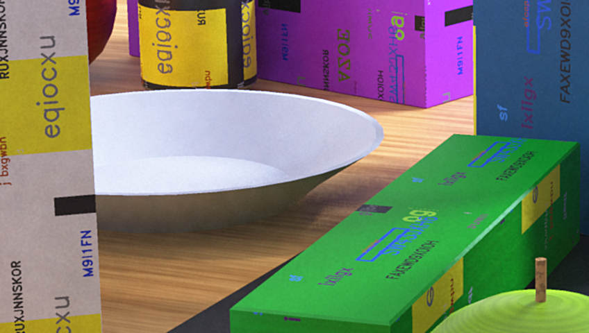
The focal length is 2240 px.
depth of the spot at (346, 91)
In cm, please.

101.5 centimetres

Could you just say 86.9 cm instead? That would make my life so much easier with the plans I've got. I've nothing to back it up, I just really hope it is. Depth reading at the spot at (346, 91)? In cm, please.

101.5 centimetres

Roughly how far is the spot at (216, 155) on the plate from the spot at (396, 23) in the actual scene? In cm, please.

13 centimetres

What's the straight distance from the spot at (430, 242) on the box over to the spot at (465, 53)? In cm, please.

34.5 centimetres

